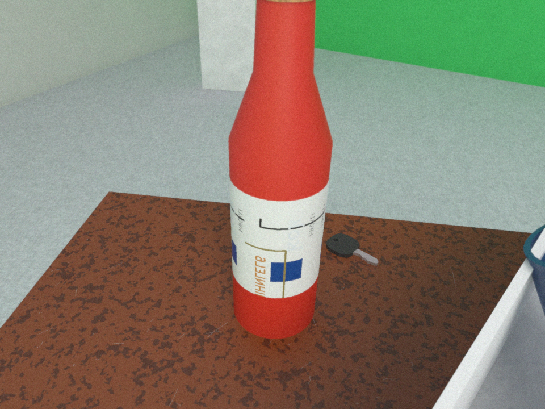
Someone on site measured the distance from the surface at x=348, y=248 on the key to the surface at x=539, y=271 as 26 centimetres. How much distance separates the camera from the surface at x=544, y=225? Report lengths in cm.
30 centimetres
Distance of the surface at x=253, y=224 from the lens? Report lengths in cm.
34 centimetres
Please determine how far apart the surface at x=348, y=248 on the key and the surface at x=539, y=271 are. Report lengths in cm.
26 centimetres
